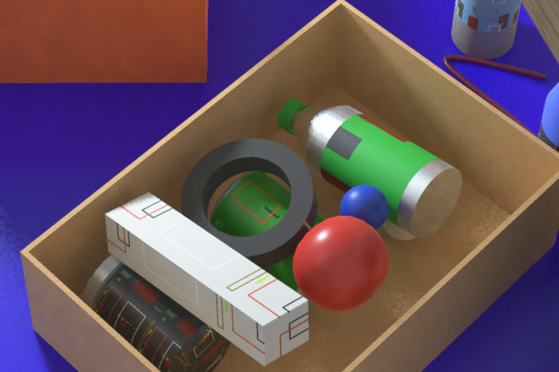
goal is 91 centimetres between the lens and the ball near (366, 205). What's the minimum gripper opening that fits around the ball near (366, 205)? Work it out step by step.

Distance ≈ 147.6 cm
Edge pixels: (344, 195), (387, 214)
Apparent size = √((387 - 344)² + (214 - 195)²) = 47 px
Focal length ≈ 1790 px
Real size = distance × apparent size / focal length = 147.6 × 47 / 1790 = 3.9 cm
